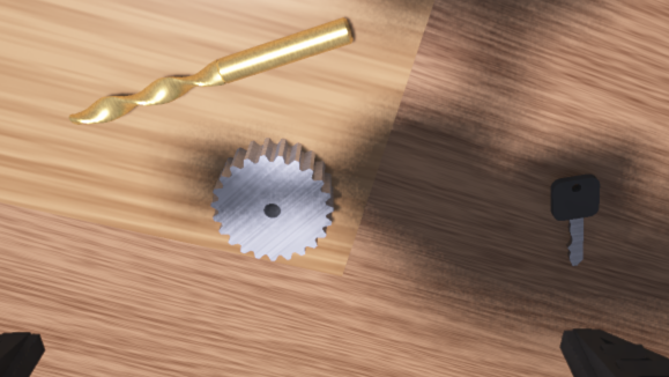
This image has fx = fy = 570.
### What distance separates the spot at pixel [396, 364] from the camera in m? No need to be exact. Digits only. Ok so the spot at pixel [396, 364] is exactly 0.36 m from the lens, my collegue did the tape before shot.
0.36

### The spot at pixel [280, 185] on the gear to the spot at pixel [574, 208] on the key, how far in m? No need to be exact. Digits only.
0.16

